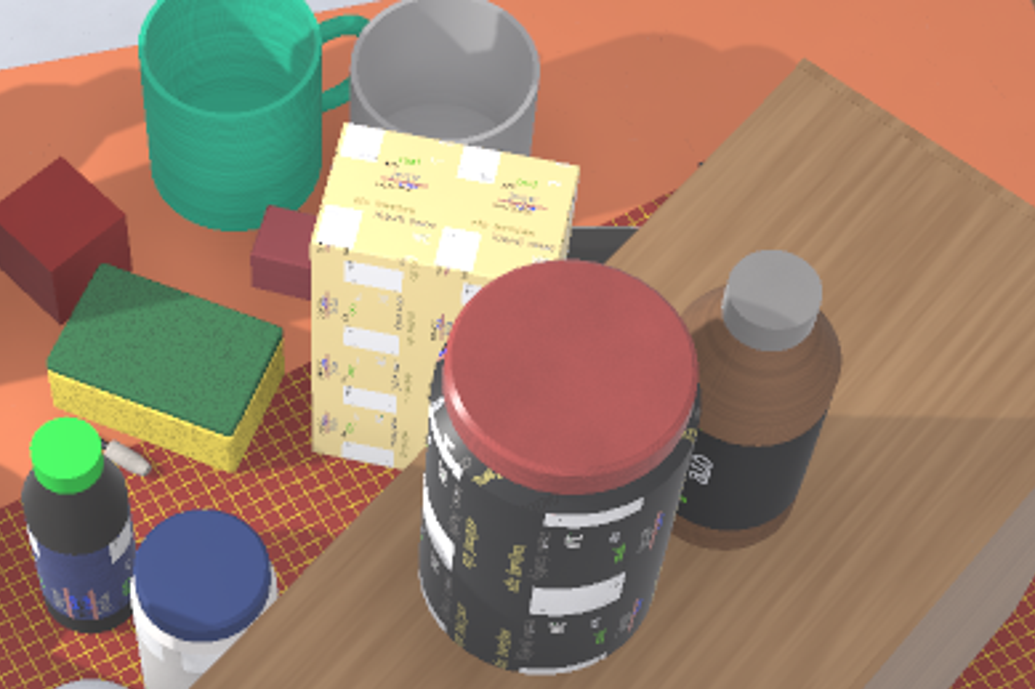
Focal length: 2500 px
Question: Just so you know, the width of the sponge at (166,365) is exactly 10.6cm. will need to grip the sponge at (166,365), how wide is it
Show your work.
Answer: Actual span = 10.6 cm (from the question)
There's nothing to calculate: the width is 10.6 cm.
